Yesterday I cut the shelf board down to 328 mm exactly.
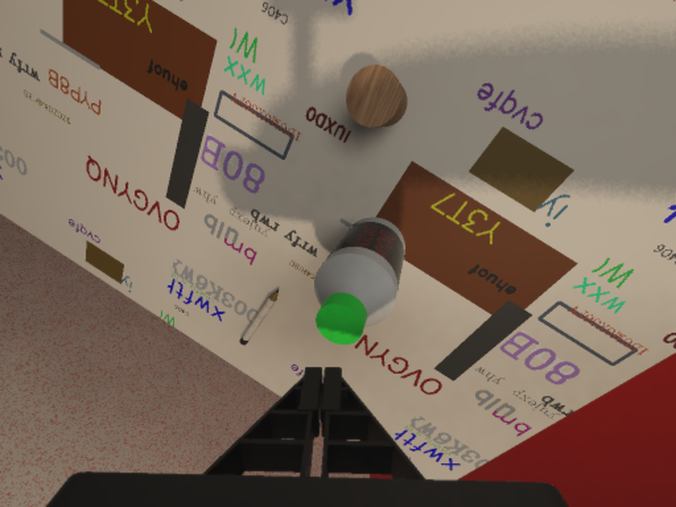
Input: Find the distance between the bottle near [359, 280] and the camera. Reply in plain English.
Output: The camera is separated from the bottle near [359, 280] by 189 mm.
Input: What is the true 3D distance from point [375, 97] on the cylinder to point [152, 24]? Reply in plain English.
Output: Going straight from point [375, 97] on the cylinder to point [152, 24] covers 238 mm.
